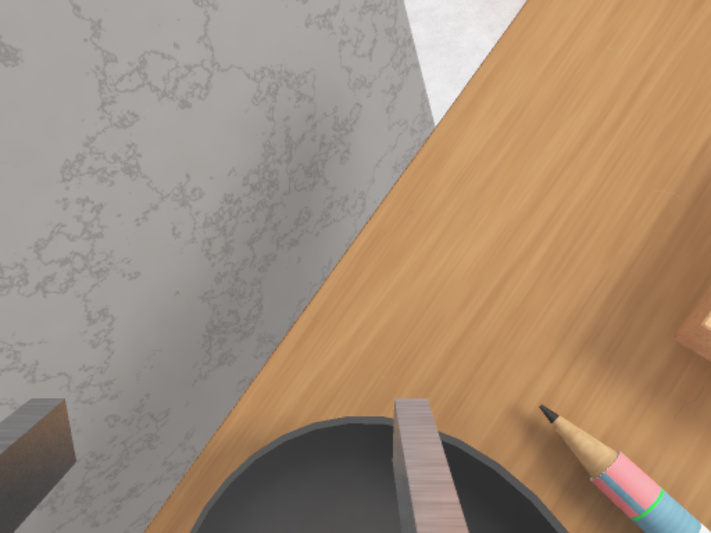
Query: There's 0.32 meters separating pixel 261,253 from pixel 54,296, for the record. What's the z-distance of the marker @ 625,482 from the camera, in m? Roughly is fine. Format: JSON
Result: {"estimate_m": 0.19}
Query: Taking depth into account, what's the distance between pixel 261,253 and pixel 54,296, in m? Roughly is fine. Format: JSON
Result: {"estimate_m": 0.32}
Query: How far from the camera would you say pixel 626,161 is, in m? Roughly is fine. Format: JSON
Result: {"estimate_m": 0.25}
